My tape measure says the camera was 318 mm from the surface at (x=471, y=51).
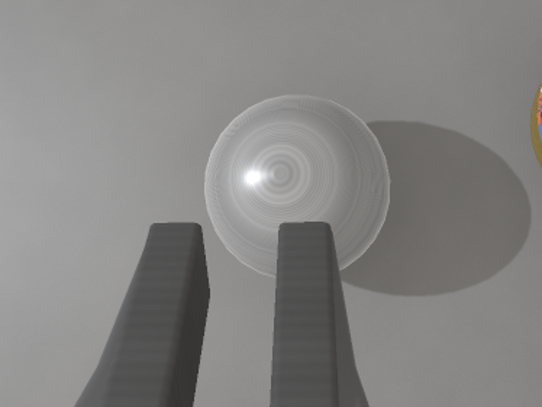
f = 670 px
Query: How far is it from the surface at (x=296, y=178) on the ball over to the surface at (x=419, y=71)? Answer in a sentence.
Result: The vector from the surface at (x=296, y=178) on the ball to the surface at (x=419, y=71) has a length of 111 mm.
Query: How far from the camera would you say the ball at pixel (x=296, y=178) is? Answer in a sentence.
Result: The camera is separated from the ball at pixel (x=296, y=178) by 249 mm.
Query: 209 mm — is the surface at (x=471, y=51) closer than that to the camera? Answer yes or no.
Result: no
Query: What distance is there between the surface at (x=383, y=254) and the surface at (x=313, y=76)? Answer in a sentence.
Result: A straight line from the surface at (x=383, y=254) to the surface at (x=313, y=76) would be 94 mm long.
